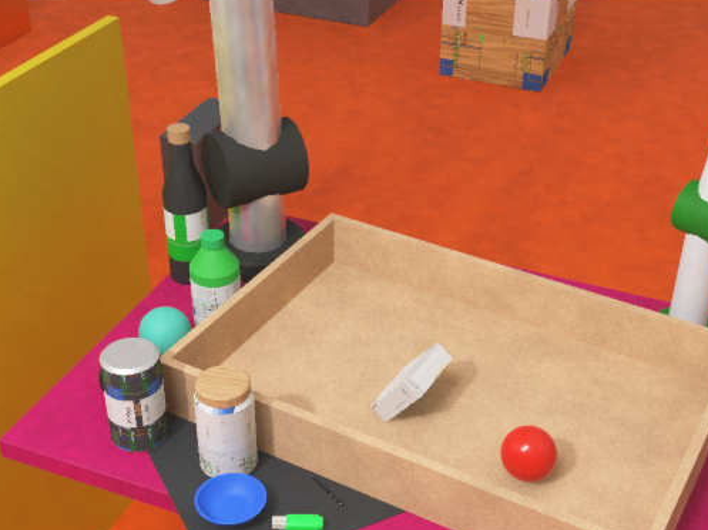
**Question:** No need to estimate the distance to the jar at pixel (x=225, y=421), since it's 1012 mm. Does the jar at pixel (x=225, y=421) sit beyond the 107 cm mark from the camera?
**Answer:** No.

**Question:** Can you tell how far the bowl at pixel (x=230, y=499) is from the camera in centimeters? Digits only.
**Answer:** 103.4

